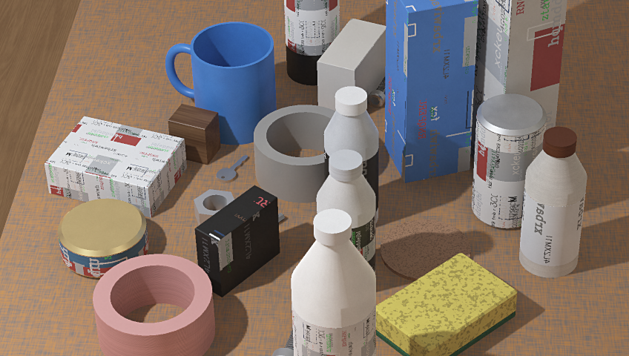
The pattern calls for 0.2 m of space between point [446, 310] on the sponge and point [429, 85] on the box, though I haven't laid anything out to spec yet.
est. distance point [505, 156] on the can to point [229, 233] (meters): 0.27
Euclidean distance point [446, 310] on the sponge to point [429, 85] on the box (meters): 0.24
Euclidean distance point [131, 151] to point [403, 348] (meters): 0.37
